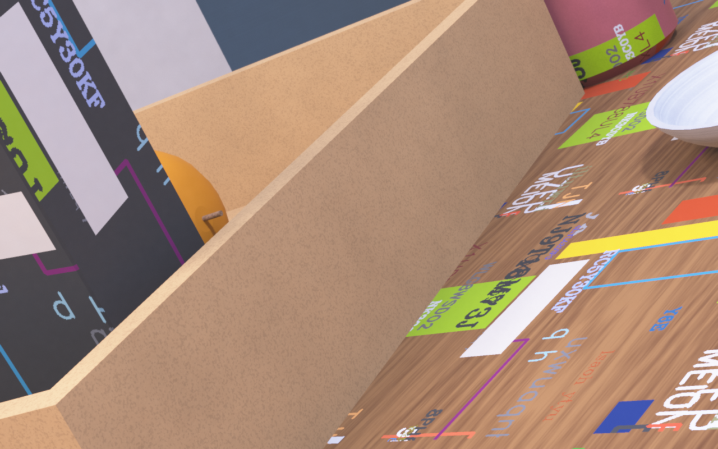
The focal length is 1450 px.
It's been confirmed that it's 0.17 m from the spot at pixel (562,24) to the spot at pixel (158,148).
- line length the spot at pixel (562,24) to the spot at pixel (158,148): 0.17 m
